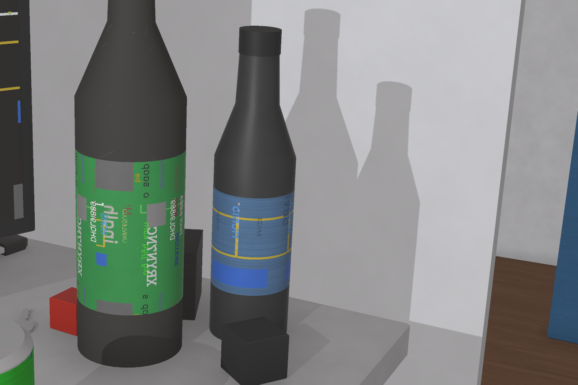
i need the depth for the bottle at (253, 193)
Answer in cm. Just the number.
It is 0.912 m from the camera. 91.2
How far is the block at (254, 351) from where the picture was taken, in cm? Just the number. 86.9
